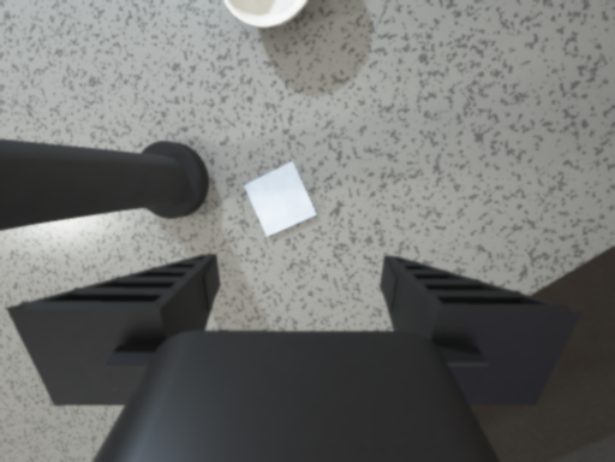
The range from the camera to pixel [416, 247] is 31.3 centimeters.
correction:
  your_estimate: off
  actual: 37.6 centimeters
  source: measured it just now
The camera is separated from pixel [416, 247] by 37.6 centimeters.
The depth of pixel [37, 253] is 51.5 centimeters.
